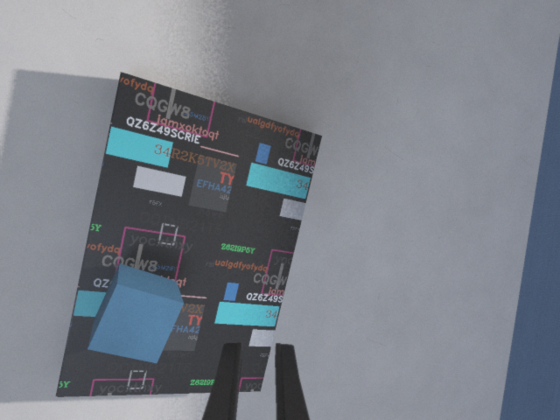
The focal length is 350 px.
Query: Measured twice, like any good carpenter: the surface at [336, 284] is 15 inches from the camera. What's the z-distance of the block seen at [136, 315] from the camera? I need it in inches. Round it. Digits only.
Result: 9
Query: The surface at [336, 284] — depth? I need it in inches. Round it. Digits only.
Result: 15
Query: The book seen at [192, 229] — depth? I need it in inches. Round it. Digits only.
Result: 11
